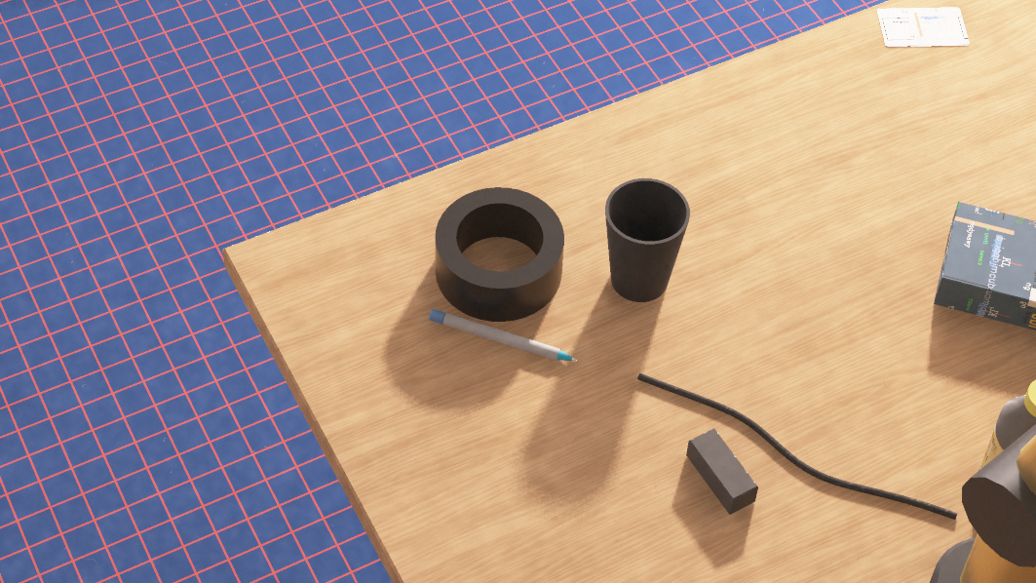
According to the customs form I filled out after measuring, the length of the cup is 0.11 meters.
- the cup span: 0.11 meters
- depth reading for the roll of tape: 1.67 meters
